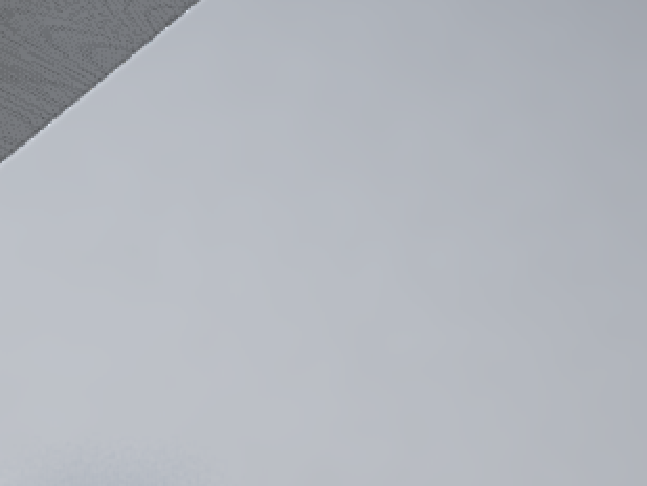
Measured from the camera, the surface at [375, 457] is 436 millimeters away.
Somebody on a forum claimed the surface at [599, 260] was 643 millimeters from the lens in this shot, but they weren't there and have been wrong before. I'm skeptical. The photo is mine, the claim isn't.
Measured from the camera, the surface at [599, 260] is 619 millimeters away.
